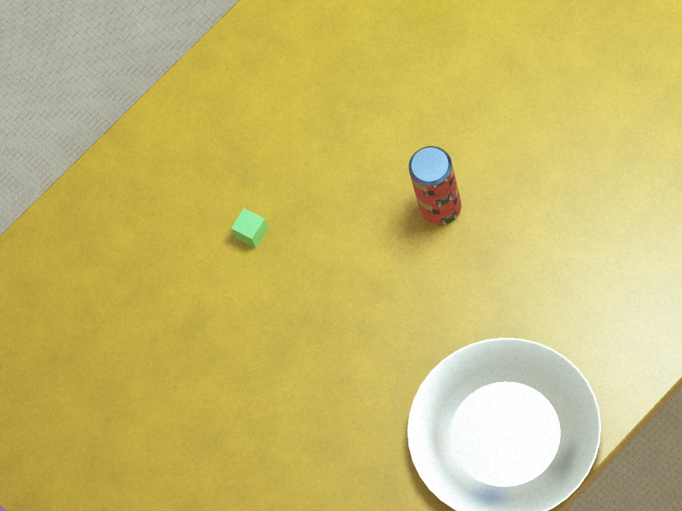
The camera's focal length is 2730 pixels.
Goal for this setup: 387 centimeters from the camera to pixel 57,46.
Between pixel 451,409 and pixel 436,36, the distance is 51 centimeters.
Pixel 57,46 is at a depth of 463 centimeters.
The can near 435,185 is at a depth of 331 centimeters.
